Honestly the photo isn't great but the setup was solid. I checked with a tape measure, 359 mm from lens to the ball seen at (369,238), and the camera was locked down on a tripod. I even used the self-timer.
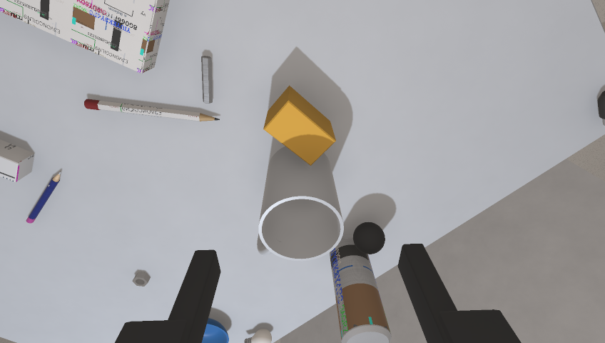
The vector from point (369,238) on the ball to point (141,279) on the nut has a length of 334 mm.
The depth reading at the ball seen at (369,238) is 359 mm.
